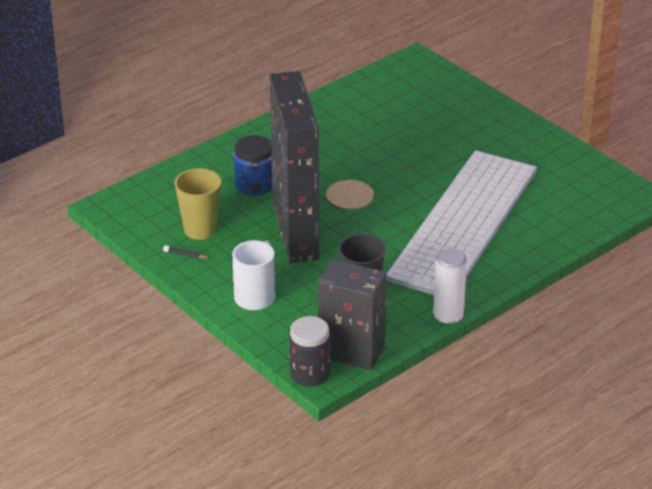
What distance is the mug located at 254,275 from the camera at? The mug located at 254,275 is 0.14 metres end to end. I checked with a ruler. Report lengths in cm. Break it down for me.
Actual span = 14.0 cm (from the question)
Edges: (252, 241), (255, 308)
Span in the image = √((255 − 252)² + (308 − 241)²) = 67 px
Focal length ≈ 1860 px
Depth = focal length × actual span ÷ span in the image = 1860 × 14.0 ÷ 67 = 388.7 cm
